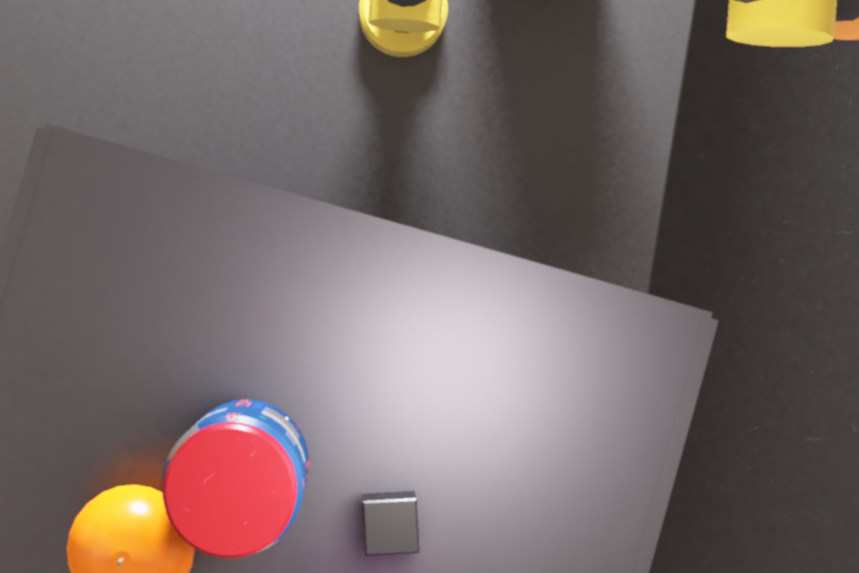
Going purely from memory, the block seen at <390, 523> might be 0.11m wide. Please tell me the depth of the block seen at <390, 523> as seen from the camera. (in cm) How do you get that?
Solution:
Actual span ≈ 3.0 cm
Edge pixels: (363, 524), (417, 521)
Span in pixels = √((417 - 363)² + (524 - 521)²) = 54 px
Focal length ≈ 1430 px
Depth = focal length · actual span / span in pixels = 1430 · 3.0 / 54 = 79.4 cm
